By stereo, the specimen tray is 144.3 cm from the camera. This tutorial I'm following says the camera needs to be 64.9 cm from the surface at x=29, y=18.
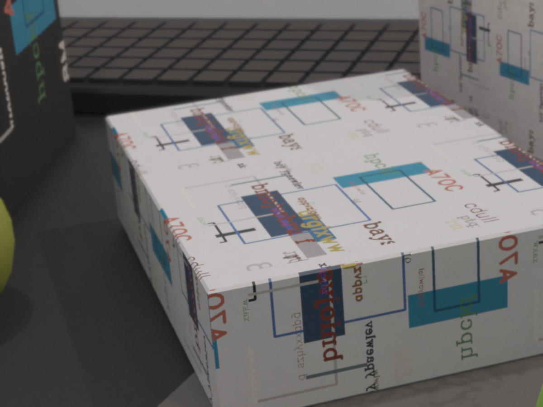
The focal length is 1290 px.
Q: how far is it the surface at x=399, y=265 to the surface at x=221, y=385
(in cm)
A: 6.1cm
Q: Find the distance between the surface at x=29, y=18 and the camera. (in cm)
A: 56.3cm
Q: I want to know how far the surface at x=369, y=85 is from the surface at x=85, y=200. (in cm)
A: 13.1cm
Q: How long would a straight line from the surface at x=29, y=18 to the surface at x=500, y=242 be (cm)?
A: 27.2cm
